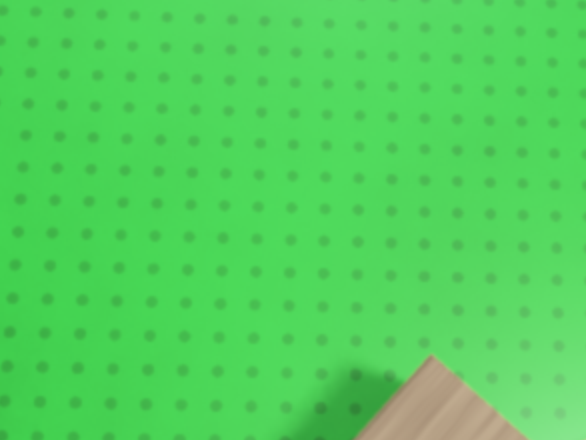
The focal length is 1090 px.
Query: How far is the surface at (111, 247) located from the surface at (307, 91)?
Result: Approx. 6.9 cm.
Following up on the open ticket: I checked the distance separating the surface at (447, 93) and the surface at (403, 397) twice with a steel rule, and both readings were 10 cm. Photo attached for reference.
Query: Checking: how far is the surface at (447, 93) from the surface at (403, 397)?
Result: 10 cm.
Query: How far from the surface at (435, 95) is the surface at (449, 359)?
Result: Approx. 7.2 cm.
